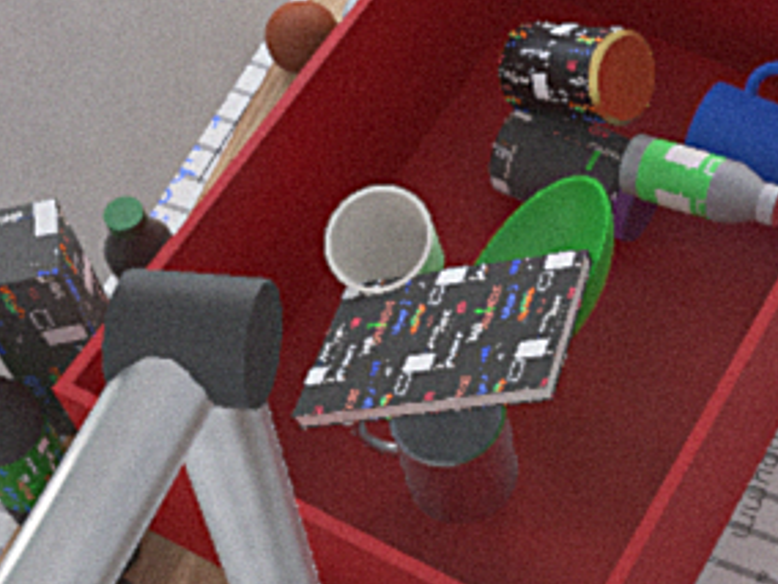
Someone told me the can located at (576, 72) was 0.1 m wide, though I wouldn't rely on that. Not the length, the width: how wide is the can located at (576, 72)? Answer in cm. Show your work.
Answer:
Depth ≈ 143.3 cm
Edges: (571, 119), (582, 29)
Size in the image = √((582 - 571)² + (119 - 29)²) = 91 px
Focal length ≈ 1850 px
Physical size = depth · size in the image / focal length = 143.3 · 91 / 1850 = 7.0 cm
